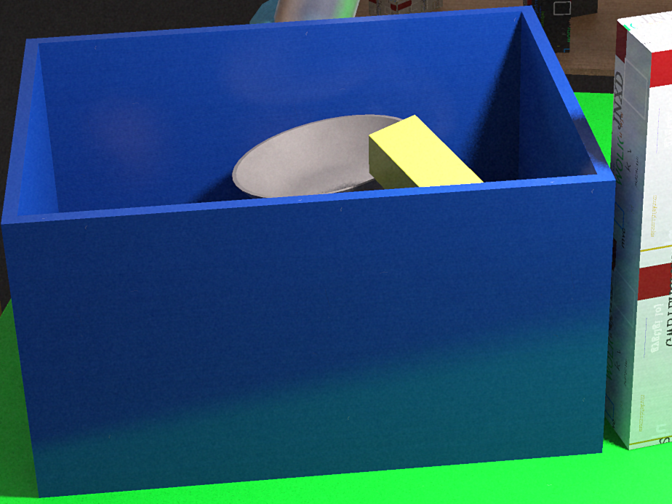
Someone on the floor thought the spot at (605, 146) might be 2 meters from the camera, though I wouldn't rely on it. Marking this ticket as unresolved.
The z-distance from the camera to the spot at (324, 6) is 1.56 meters.
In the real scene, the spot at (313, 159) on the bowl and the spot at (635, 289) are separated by 0.31 meters, point to point.
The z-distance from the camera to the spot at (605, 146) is 1.73 meters.
